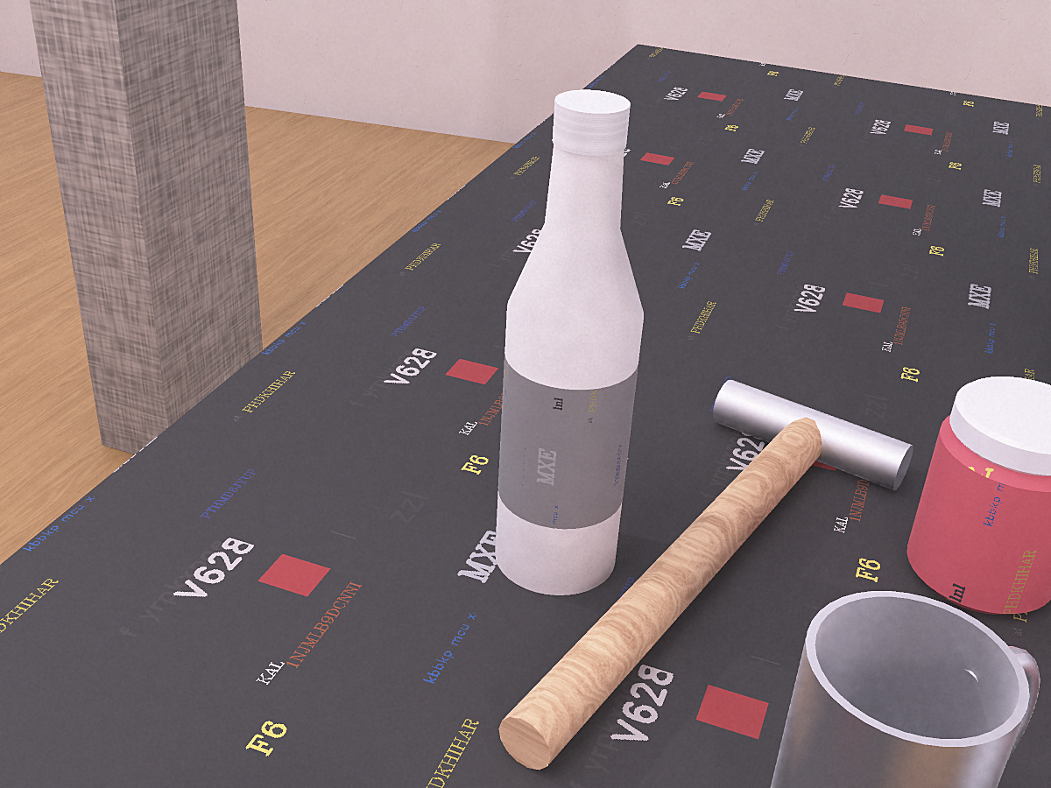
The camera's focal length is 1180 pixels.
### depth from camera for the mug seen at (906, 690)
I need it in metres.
0.422 metres.

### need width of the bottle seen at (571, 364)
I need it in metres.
0.058 metres.

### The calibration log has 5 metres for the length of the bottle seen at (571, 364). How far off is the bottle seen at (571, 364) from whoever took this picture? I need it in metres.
0.498 metres.

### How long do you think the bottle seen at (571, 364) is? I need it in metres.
5 metres can't be right. It looks like about 0.234 metres.

